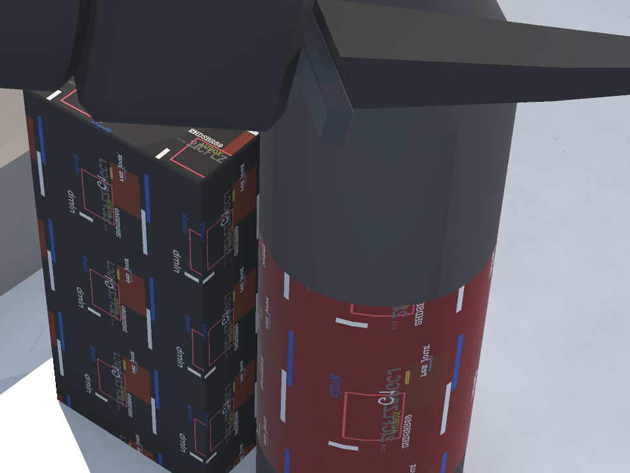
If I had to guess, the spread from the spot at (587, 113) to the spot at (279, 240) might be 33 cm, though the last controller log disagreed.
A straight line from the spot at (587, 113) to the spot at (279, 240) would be 36.6 cm long.
